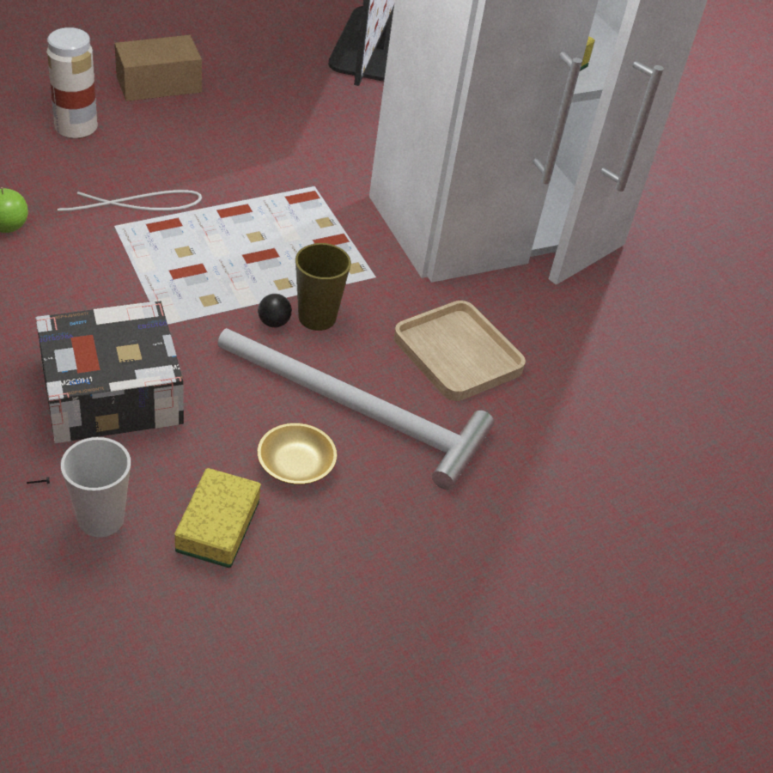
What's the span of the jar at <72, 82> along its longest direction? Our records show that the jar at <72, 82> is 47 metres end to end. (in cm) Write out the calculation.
47 metres can't be right, so I'll go by the picture.
Distance ≈ 168.3 cm
Edge pixels: (68, 27), (75, 138)
Apparent span = √((75 − 68)² + (138 − 27)²) = 111 px
Focal length ≈ 1170 px
True span = distance × apparent span / focal length = 168.3 × 111 / 1170 = 16.0 cm
